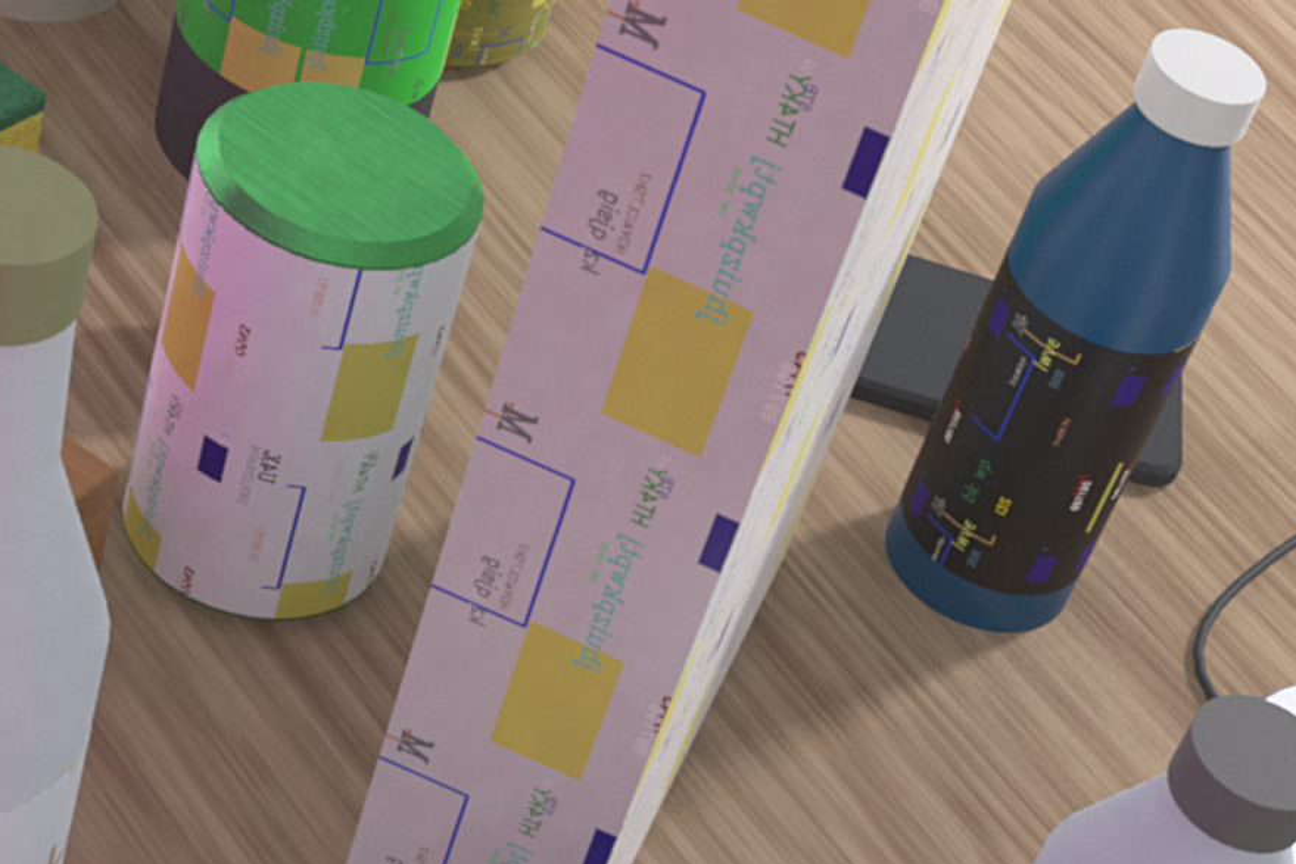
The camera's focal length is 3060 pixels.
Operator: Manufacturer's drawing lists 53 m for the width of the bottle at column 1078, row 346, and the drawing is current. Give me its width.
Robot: 53 m can't be right. It looks like about 53 mm.
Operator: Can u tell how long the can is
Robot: About 132 mm.
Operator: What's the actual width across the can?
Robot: Looks like 64 mm.
